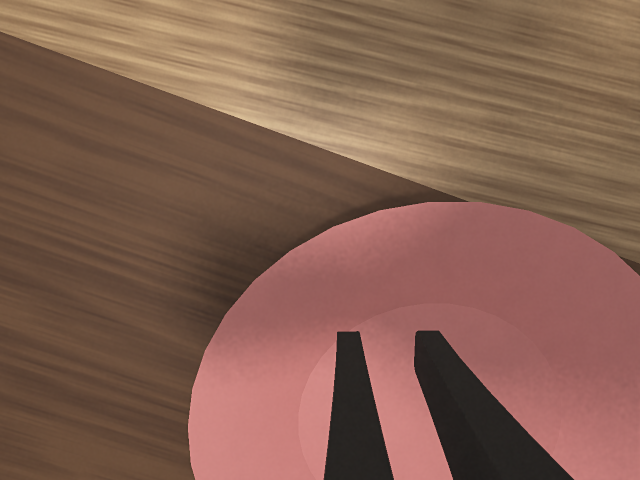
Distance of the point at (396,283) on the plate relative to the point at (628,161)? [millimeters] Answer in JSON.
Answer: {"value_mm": 87}
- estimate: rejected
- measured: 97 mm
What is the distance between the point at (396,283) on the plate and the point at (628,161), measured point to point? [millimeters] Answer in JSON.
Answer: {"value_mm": 97}
